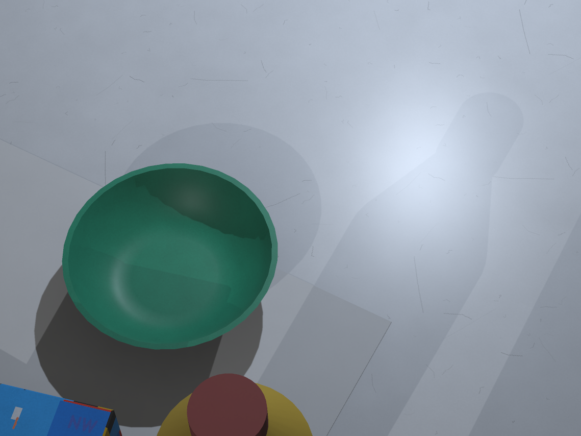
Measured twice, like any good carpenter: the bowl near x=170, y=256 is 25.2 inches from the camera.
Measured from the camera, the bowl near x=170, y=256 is 25.2 inches away.
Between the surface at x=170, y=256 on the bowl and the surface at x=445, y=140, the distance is 5.9 inches.
